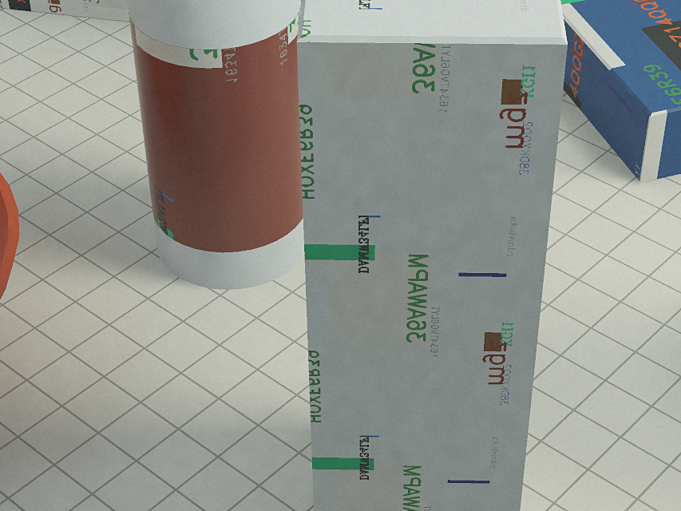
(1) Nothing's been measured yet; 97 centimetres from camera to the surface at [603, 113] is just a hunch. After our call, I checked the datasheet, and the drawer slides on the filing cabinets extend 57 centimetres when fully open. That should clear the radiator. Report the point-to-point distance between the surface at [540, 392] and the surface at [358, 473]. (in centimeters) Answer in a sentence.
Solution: I get 13.6 centimetres.
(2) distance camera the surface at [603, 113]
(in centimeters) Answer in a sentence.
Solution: It's roughly 50.5 centimetres from the lens.
